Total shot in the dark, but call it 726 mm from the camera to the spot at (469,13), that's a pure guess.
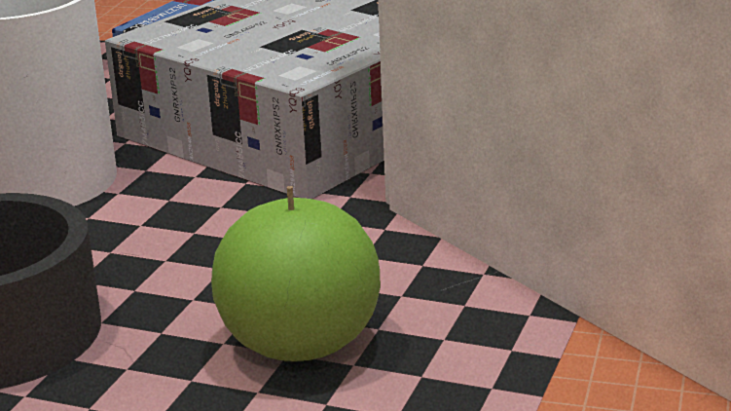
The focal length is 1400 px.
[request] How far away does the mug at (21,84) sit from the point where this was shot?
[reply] about 710 mm
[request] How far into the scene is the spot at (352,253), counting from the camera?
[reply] about 575 mm
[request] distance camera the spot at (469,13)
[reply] about 625 mm
